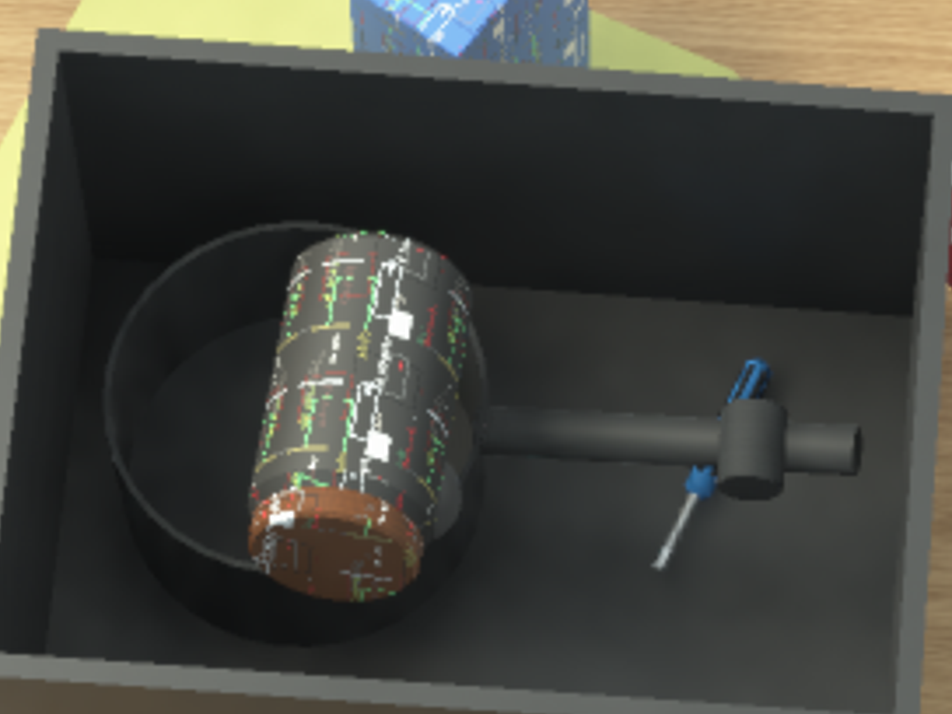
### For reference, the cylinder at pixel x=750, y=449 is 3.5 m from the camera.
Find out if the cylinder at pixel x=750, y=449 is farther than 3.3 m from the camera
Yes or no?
yes

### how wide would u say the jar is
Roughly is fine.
0.1 m

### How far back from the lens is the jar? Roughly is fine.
3.4 m

